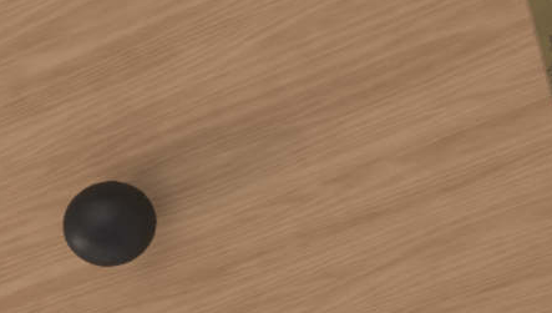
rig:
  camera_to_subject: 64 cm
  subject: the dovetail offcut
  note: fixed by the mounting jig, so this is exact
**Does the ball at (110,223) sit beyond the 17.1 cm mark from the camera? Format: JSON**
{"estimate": true}

